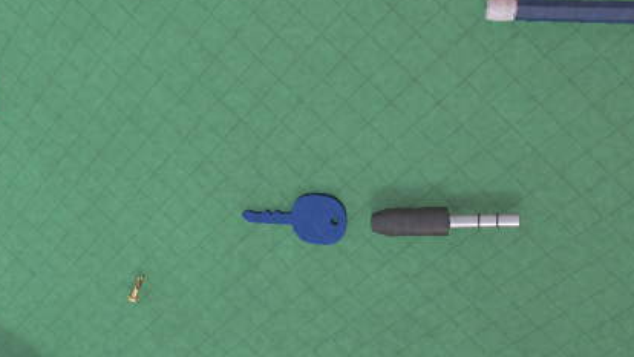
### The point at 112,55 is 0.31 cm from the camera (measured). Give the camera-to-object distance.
That 0.31 cm doesn't fit this picture. I'd estimate 0.306 m.

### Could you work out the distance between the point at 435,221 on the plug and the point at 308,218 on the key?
About 0.06 m.

